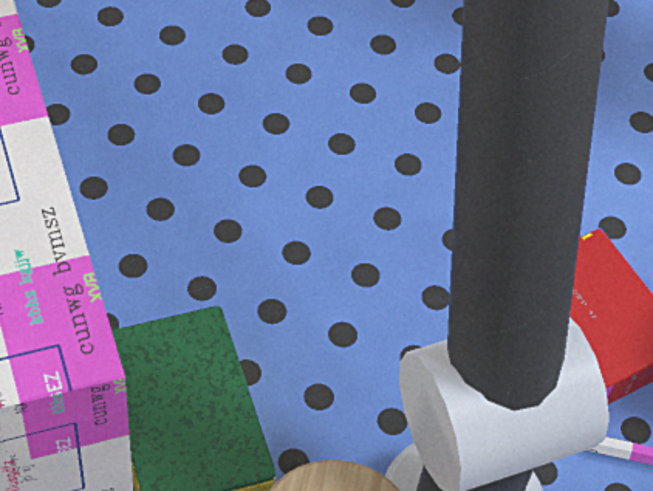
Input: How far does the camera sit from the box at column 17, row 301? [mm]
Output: The box at column 17, row 301 sits about 561 millimetres away.
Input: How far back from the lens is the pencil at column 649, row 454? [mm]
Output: Estimated at 871 millimetres.
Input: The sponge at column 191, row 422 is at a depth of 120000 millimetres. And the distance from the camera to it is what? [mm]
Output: I think there's been a mix-up: it looks like 832 millimetres, not 120000 millimetres.
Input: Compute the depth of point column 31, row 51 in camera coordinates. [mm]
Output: 1009 millimetres from the camera.
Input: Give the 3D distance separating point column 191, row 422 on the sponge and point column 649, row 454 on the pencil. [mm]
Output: ~253 millimetres
